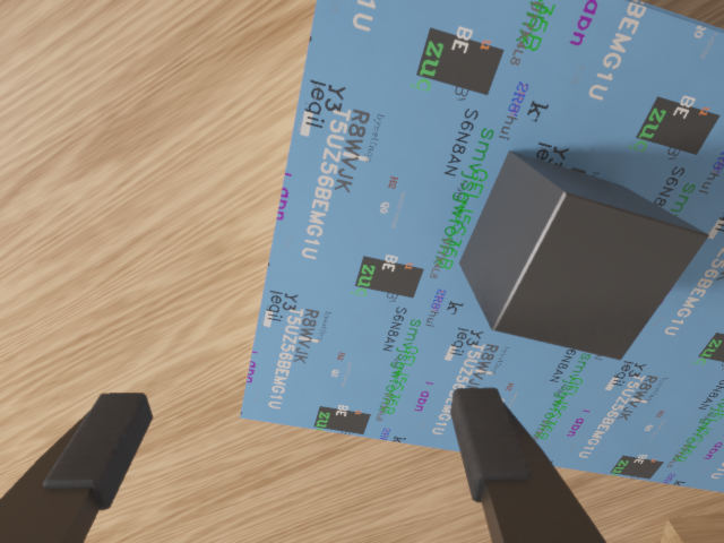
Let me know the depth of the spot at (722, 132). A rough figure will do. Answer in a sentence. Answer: The spot at (722, 132) sits about 13 cm away.
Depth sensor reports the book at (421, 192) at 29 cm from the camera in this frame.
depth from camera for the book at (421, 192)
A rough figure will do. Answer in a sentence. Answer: You said it's 29 cm.
